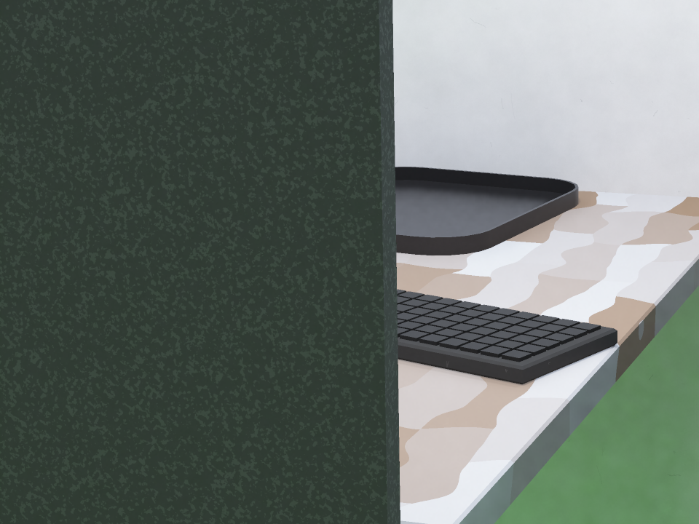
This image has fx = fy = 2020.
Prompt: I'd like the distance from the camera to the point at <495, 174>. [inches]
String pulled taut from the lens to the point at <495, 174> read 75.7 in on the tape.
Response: 75.7 in

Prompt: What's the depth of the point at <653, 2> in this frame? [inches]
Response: 72.7 in

